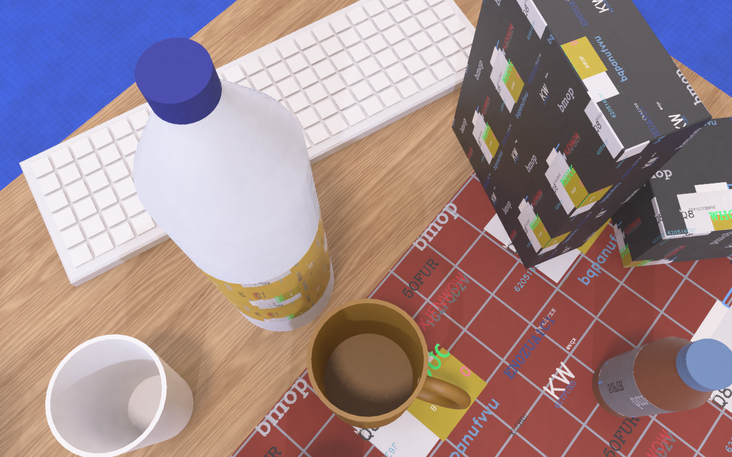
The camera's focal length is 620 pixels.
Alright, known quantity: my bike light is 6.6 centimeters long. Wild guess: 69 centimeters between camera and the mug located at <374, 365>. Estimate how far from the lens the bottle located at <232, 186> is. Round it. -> About 28 centimeters
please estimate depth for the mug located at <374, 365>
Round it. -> About 50 centimeters
